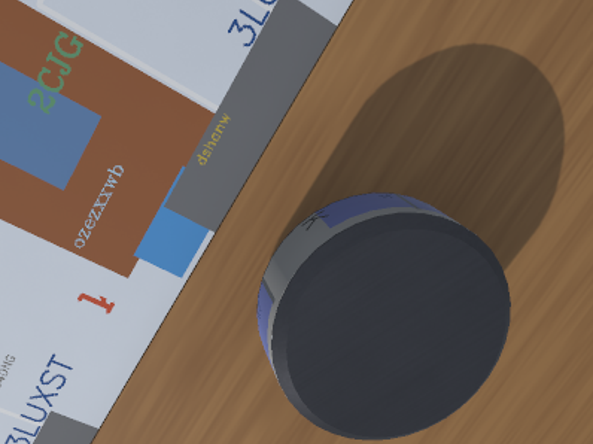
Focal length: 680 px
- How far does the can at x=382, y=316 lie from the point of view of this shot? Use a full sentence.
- The z-distance from the camera to the can at x=382, y=316 is 8.7 in.
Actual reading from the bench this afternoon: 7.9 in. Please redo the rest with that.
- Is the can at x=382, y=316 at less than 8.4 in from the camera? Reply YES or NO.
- YES
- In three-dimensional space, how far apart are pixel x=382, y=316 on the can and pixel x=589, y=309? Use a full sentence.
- Pixel x=382, y=316 on the can and pixel x=589, y=309 are 4 in apart.
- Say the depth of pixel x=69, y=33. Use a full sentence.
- The scene depth at pixel x=69, y=33 is 7.5 in.
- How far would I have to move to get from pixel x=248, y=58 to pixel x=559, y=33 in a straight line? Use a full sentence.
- Taking depth into account, pixel x=248, y=58 and pixel x=559, y=33 are 3.9 in apart.
